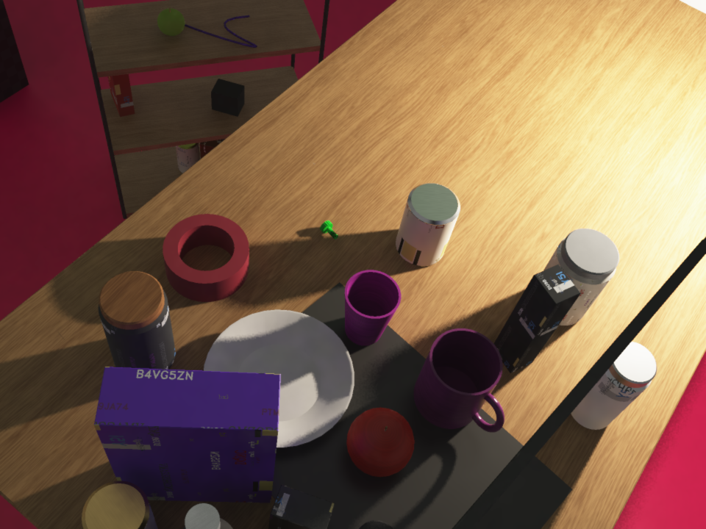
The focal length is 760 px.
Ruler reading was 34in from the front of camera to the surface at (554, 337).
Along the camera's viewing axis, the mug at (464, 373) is 32in out.
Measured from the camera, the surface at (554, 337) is 34in away.
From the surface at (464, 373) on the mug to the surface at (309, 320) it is 7in.
